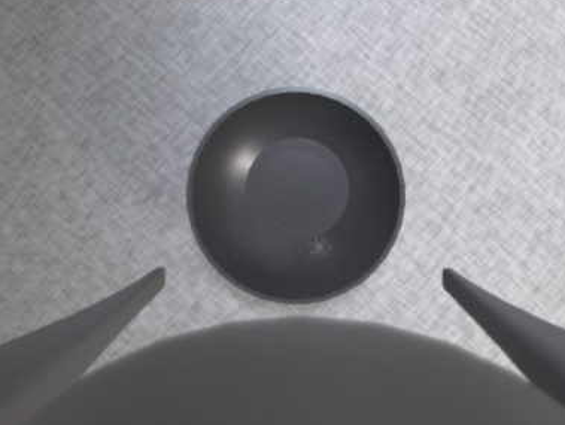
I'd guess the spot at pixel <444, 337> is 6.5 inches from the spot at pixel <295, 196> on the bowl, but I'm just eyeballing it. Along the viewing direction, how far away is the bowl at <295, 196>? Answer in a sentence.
The bowl at <295, 196> sits 12 inches from the camera.

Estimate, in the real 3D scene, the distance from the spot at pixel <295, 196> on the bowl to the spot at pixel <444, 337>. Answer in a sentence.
The distance from the spot at pixel <295, 196> on the bowl to the spot at pixel <444, 337> is 5.5 inches.

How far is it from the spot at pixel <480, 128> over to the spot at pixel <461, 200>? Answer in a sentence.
Measured point to point, the spot at pixel <480, 128> and the spot at pixel <461, 200> are 1.9 inches apart.

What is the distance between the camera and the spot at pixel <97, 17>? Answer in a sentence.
The spot at pixel <97, 17> is at a depth of 11.6 inches.

